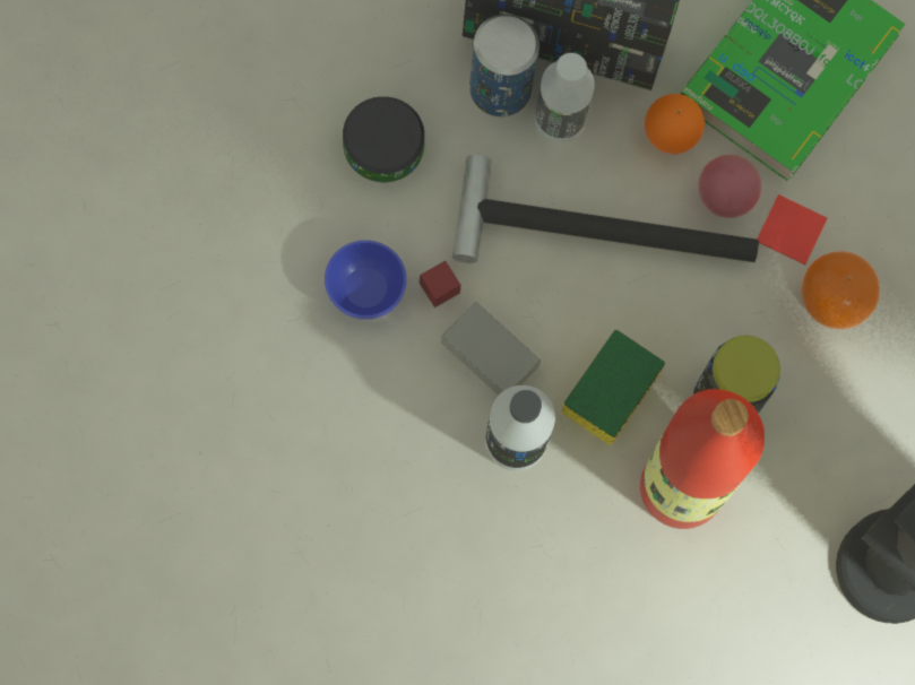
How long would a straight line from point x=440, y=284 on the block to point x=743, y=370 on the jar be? roughly 1.1 feet
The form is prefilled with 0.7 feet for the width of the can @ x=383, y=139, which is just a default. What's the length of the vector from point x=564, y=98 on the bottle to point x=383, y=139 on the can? Around 0.6 feet, point to point.
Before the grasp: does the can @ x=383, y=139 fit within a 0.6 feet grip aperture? yes
